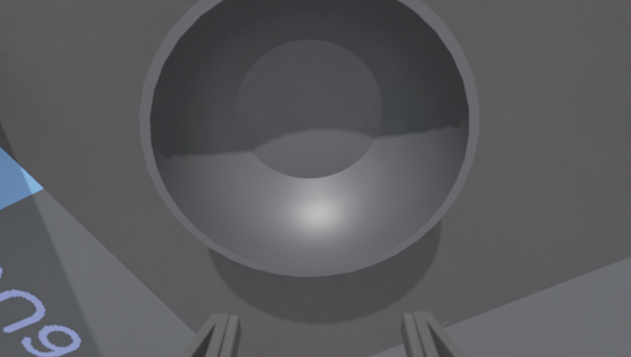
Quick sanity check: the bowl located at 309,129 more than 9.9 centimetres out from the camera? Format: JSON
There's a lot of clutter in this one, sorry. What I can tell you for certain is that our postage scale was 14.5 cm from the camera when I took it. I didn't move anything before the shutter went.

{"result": true}

